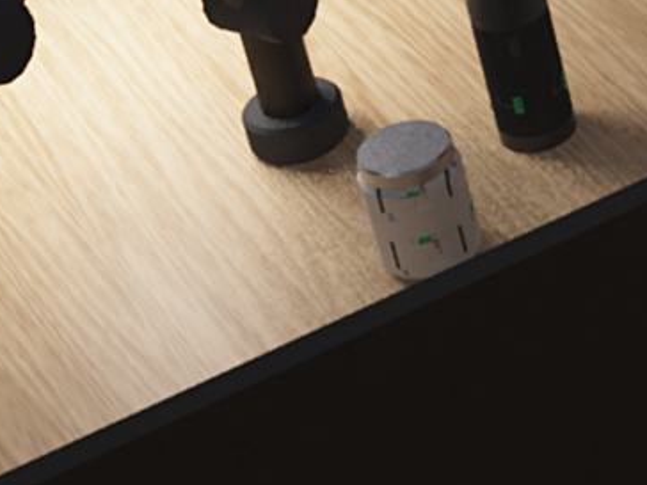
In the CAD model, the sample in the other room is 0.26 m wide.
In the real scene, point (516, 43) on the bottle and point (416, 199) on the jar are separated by 0.17 m, point to point.
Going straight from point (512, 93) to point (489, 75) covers 0.02 m.
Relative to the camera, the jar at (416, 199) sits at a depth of 2.8 m.
